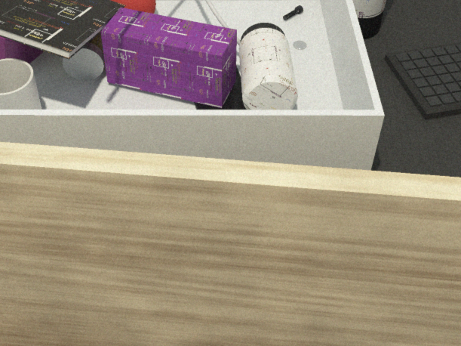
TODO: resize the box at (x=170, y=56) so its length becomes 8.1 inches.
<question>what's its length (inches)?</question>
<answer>7.1</answer>
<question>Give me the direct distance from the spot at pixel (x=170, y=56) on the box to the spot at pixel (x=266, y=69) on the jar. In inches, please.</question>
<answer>5</answer>
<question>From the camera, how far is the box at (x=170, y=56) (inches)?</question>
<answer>34.7</answer>
